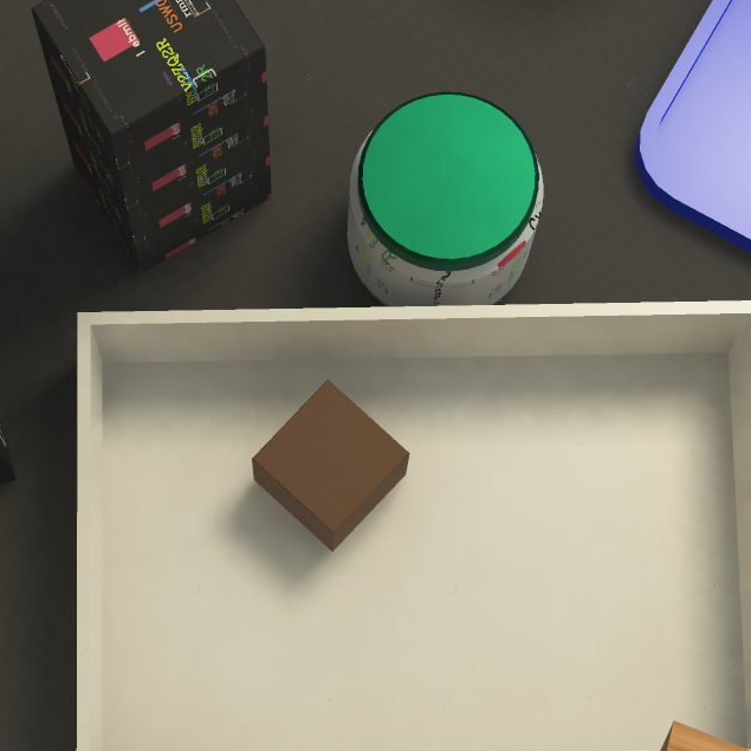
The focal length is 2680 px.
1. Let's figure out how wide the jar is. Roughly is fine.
approx. 8 centimetres
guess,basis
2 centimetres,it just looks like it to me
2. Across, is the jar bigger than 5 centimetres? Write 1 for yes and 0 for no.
1
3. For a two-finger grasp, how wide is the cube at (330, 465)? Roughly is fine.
approx. 5 centimetres
